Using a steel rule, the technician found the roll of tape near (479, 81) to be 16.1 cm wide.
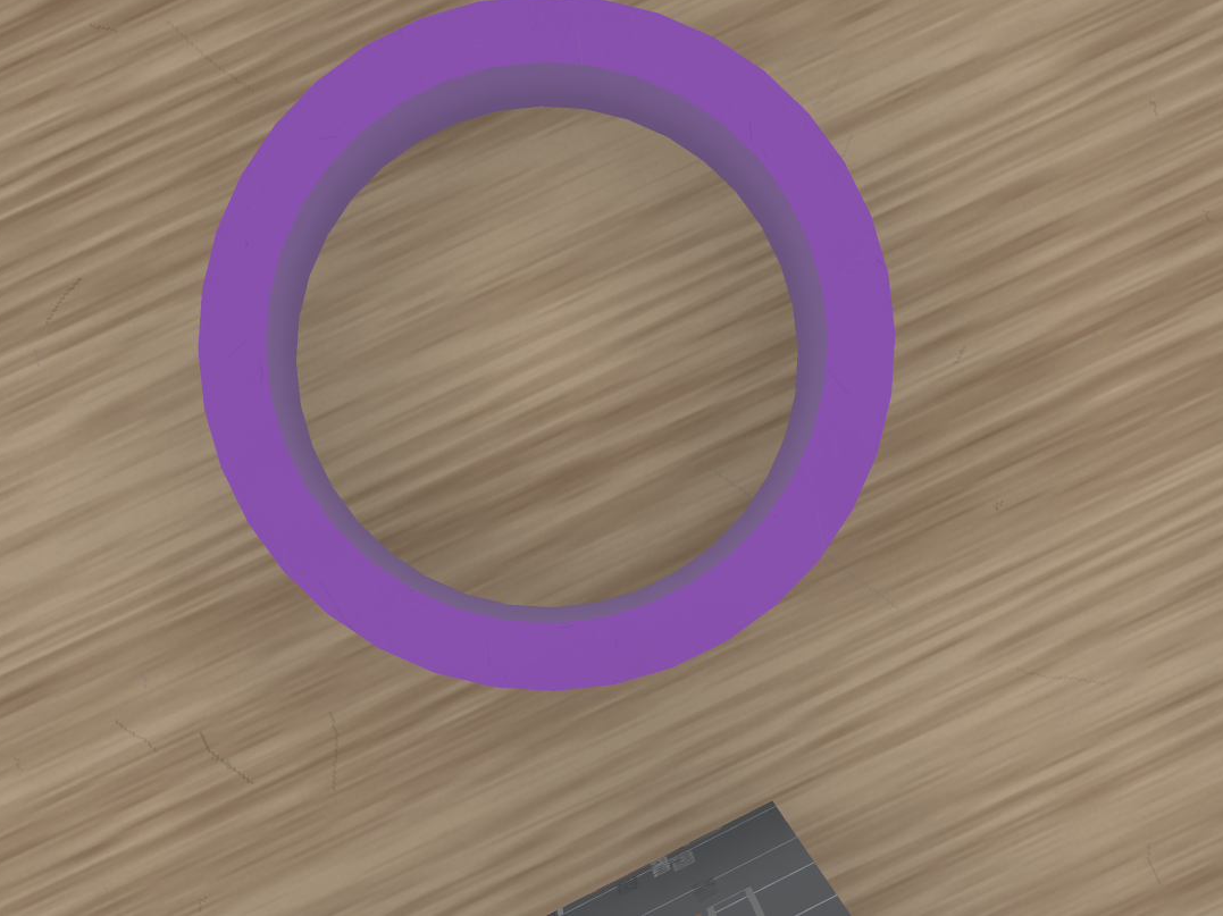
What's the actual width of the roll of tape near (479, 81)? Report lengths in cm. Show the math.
Real span = 16.1 cm (given)
Answer: 16.1 cm
